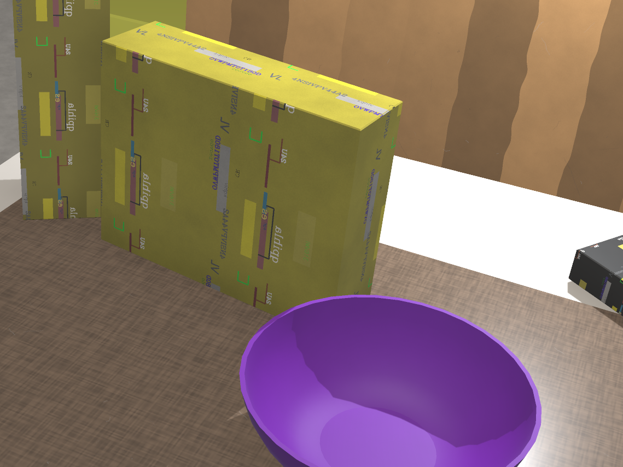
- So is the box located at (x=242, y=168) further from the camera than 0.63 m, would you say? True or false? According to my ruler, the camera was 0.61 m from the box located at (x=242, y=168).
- false
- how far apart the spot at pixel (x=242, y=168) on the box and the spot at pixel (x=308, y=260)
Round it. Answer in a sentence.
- It comes to 0.07 m.
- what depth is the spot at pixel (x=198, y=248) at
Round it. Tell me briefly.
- 0.66 m.
